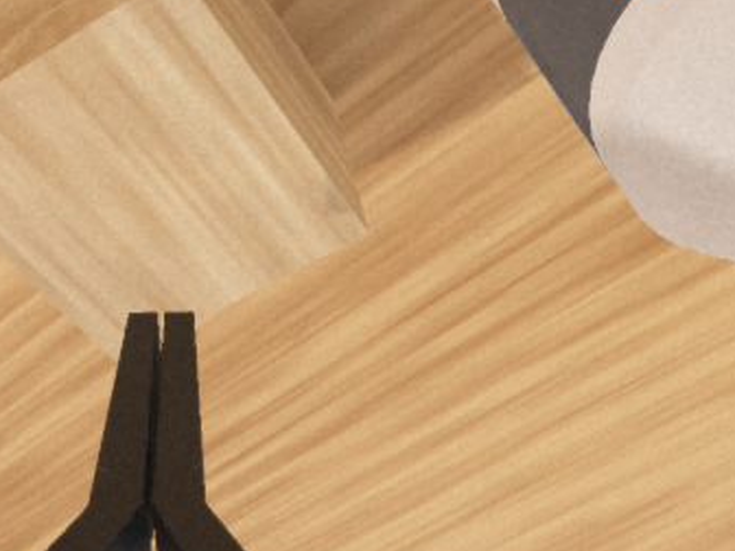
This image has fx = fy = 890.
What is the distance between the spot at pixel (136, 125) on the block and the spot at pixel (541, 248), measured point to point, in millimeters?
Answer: 127 mm
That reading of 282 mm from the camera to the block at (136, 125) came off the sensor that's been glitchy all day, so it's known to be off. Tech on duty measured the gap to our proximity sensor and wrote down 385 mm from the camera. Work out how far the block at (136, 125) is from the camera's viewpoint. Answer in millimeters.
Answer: 139 mm
